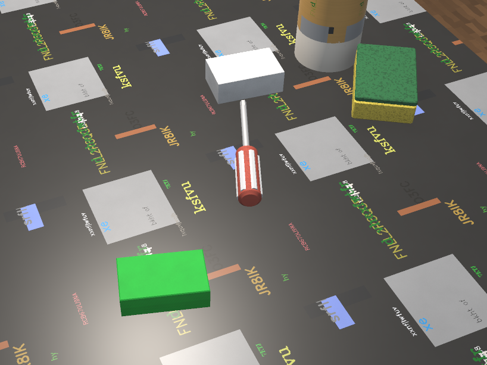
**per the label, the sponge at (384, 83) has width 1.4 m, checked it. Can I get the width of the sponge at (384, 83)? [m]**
About 0.068 m, going by the photo. Is 1.4 m a typo?

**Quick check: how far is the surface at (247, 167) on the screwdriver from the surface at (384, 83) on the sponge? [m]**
Approx. 0.198 m.

